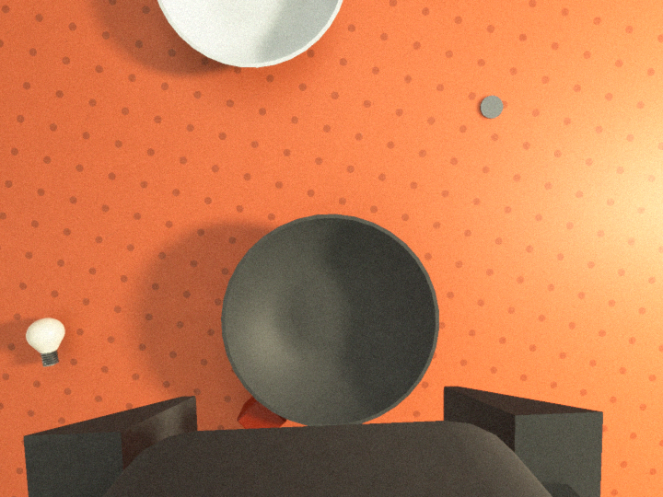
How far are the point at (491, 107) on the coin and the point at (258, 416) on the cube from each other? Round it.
It's about 0.33 metres.
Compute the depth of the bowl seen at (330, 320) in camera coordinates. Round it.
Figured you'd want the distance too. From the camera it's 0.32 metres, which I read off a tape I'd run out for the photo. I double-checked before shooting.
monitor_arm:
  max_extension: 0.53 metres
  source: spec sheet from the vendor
0.32 metres, going by the figure you gave.
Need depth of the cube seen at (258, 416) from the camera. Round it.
The depth is 0.3 metres.
